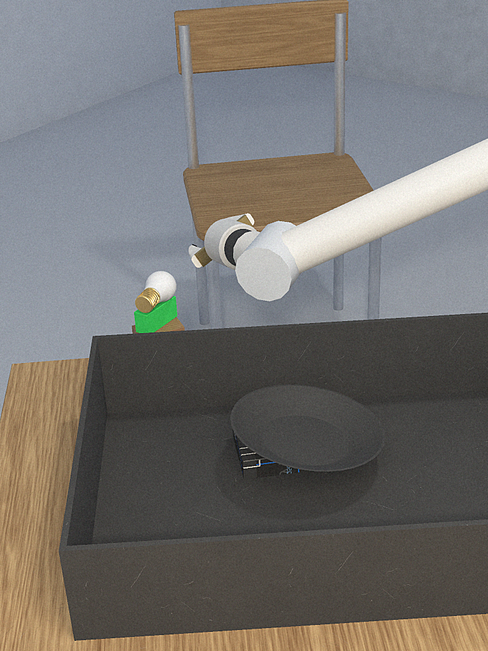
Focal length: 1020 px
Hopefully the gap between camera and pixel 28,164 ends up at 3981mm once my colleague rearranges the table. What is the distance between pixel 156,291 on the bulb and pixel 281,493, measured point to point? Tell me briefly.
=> It comes to 325mm.
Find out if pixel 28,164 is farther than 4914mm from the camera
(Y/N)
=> N
